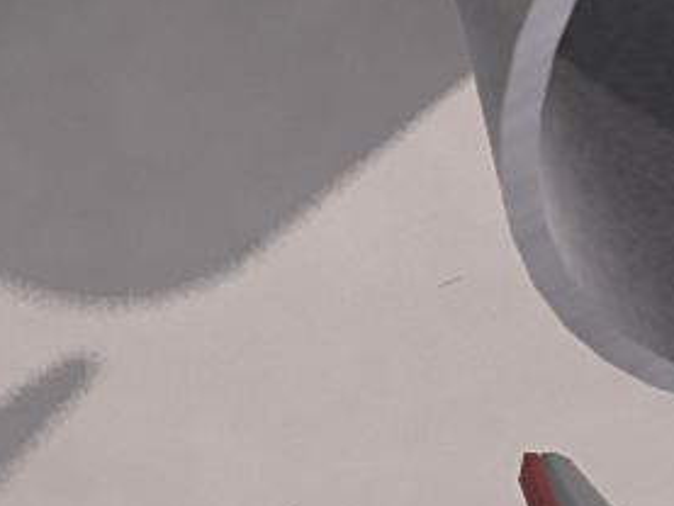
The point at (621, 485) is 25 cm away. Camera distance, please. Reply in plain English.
I'll go with the given 25 cm.
